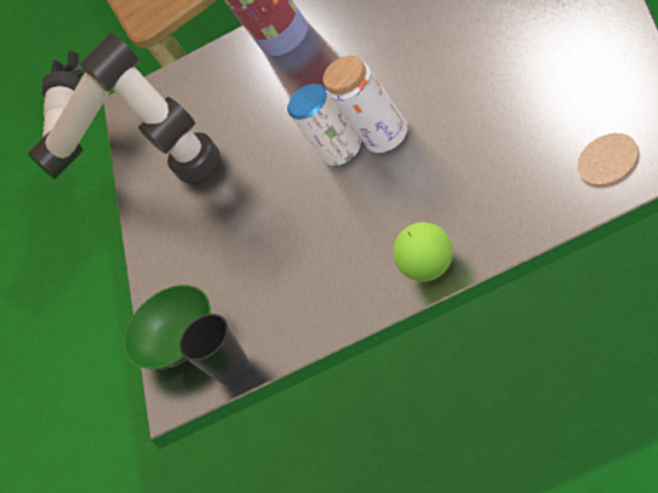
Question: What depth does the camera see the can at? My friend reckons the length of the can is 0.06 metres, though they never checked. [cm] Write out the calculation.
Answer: Physical span ≈ 13.3 cm
Opposite edges: (298, 89), (349, 160)
Span in the image = sqrt((349 - 298)^2 + (160 - 89)^2) = 87 px
Focal length ≈ 2060 px
Depth = focal length * physical span / span in the image = 2060 * 13.3 / 87 = 314.9 cm
